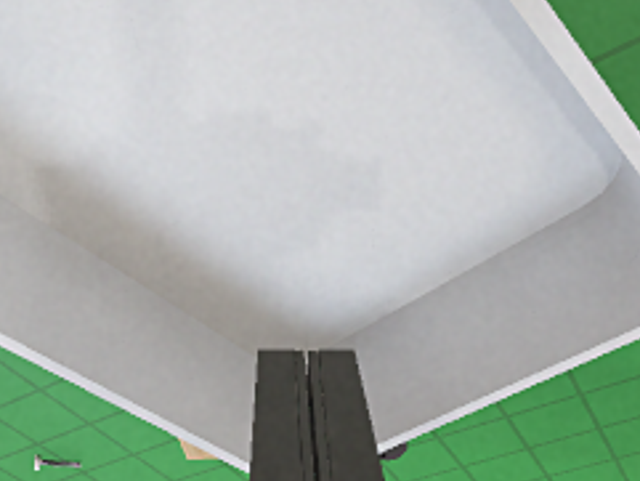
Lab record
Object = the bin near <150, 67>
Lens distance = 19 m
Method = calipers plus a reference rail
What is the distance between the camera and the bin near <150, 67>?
Roughly 19.1 centimetres. The 19 m figure must have the wrong number or unit.
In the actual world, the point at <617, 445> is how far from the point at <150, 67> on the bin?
Approximately 29.8 centimetres
